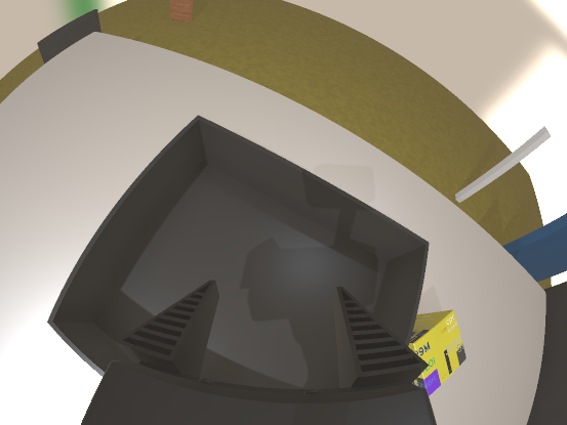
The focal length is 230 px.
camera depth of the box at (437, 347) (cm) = 16.4
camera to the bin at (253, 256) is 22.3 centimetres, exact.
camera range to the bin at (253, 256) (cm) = 22.3
